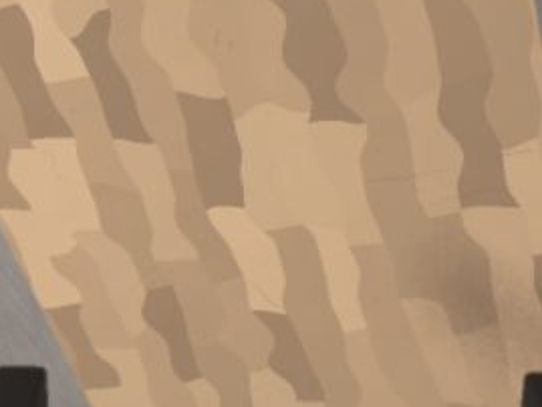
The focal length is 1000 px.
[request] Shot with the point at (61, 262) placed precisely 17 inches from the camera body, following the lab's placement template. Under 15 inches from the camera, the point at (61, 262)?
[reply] no
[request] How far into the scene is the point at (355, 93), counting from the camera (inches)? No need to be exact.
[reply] The camera is separated from the point at (355, 93) by 14 inches.
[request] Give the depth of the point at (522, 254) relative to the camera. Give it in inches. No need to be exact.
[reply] The z-distance from the camera to the point at (522, 254) is 15 inches.
